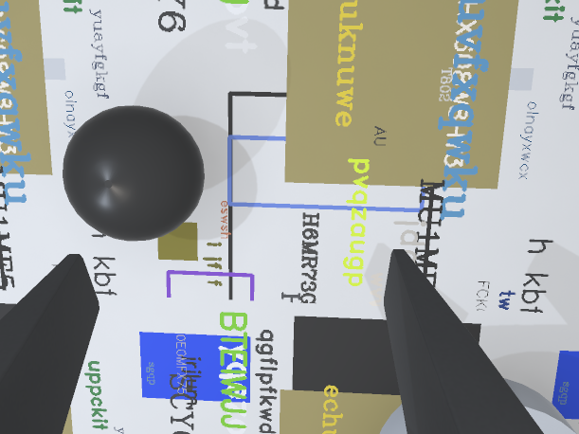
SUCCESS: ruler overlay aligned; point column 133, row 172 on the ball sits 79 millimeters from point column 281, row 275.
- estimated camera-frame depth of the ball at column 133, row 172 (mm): 150
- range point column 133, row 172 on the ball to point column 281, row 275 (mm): 79
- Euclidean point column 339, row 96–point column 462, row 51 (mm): 48
